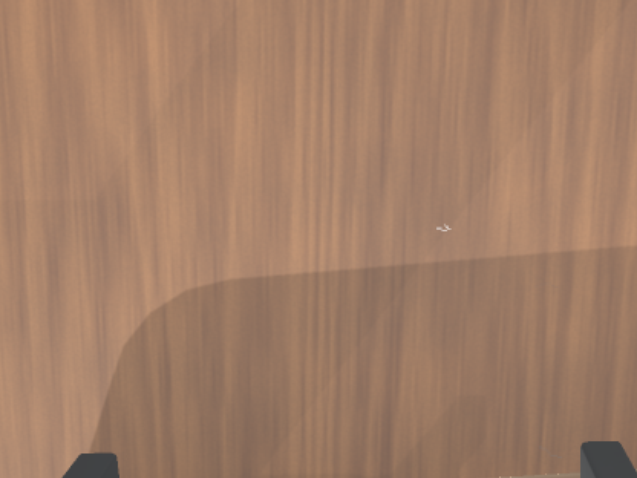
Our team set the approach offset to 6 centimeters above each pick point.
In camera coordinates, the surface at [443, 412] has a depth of 19.2 centimeters.
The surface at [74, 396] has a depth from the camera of 20.1 centimeters.
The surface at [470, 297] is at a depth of 18.5 centimeters.
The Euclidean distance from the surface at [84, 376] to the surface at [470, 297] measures 9.4 centimeters.
